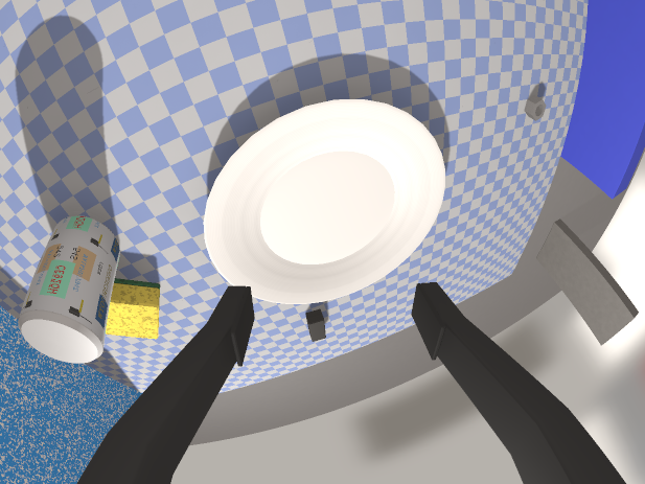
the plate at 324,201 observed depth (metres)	0.28
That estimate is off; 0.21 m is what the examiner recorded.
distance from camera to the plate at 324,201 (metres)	0.21
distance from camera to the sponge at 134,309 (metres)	0.2
